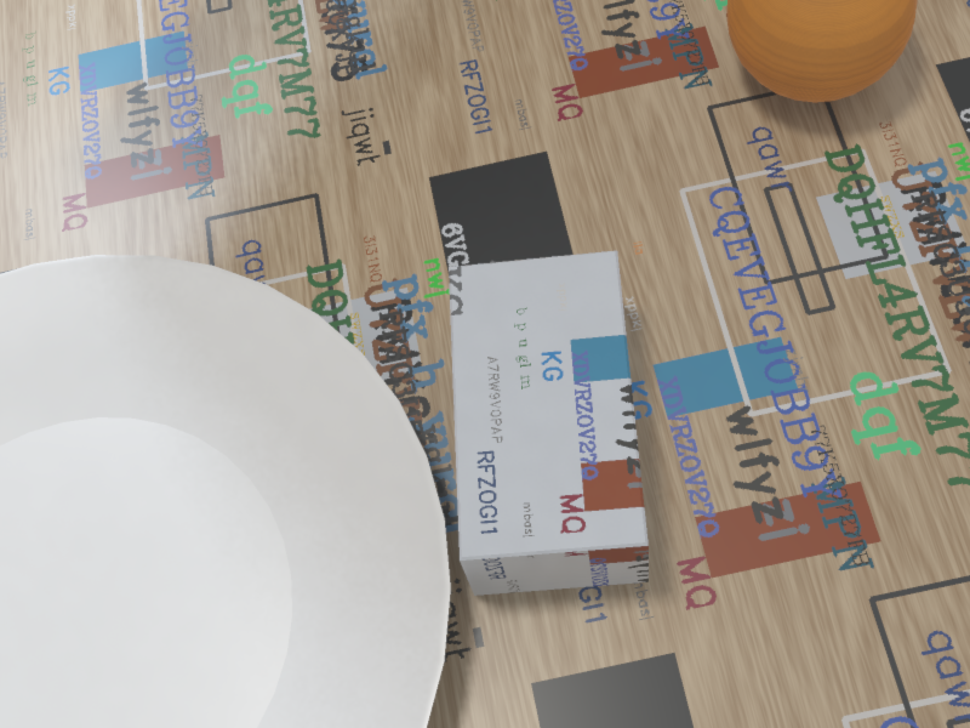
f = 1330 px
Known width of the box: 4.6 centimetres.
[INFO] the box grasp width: 4.6 centimetres
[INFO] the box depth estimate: 33.8 centimetres
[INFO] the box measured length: 8.8 centimetres
